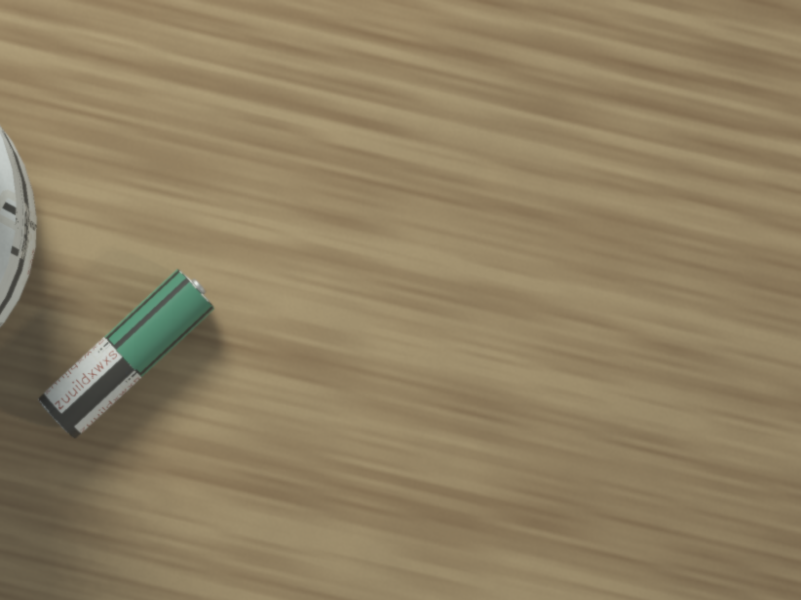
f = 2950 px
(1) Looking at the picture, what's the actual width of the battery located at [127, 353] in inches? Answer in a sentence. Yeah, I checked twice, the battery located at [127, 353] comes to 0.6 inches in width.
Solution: Measured across, the battery located at [127, 353] comes to 0.6 inches.
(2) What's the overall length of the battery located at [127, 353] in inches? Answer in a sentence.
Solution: The true length of the battery located at [127, 353], not its pixel size, is 2.1 inches.
